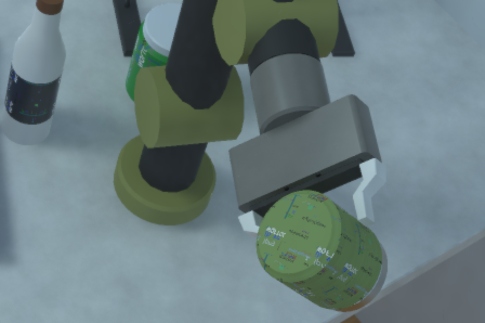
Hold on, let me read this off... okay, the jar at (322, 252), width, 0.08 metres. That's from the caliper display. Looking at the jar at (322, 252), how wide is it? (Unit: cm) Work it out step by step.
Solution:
Actual size = 8.0 cm (your figure)
So the width is 8.0 cm.
